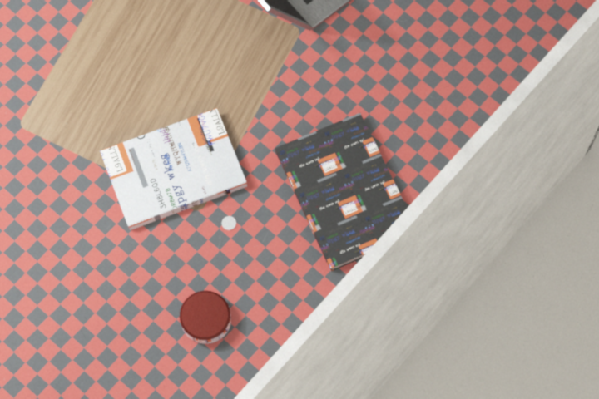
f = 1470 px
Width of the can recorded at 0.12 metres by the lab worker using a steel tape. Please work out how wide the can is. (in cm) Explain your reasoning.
Physical size = 12.0 cm (from the question)
Answer: 12.0 cm
